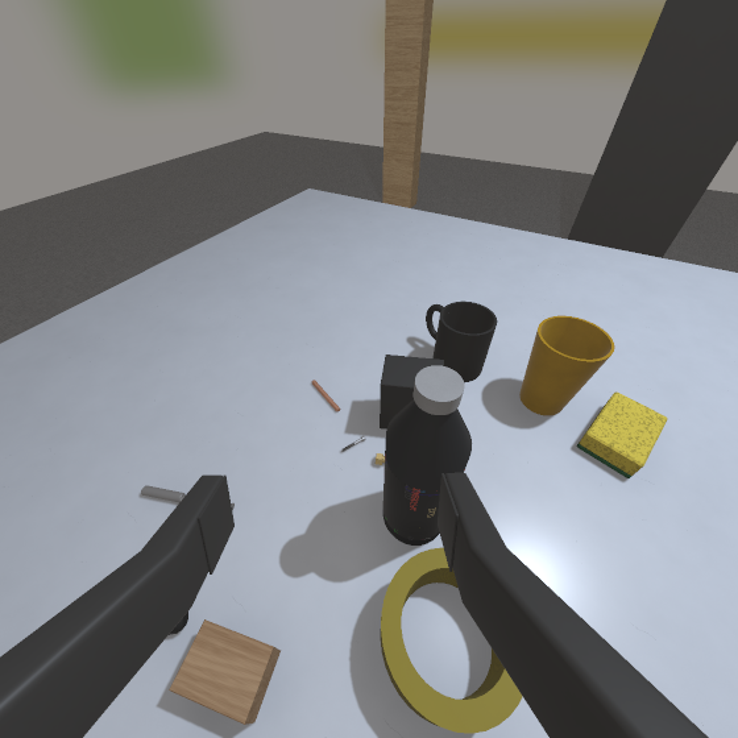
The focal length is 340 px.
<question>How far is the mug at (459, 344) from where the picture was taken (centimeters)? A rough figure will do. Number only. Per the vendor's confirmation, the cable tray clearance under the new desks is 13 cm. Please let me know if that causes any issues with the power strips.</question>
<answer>43</answer>
